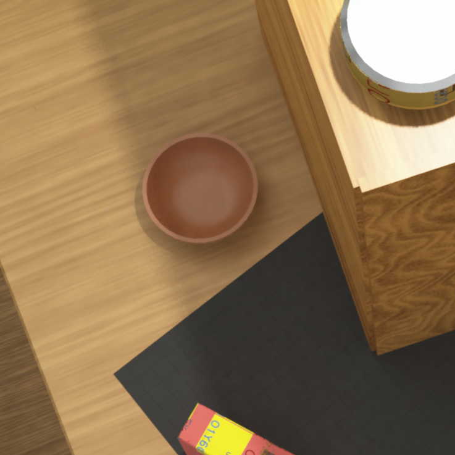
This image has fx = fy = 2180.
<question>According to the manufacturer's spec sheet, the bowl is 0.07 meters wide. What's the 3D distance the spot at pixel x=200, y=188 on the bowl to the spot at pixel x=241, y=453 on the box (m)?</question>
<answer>0.19 meters</answer>
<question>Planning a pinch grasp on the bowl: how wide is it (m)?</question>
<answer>0.07 meters</answer>
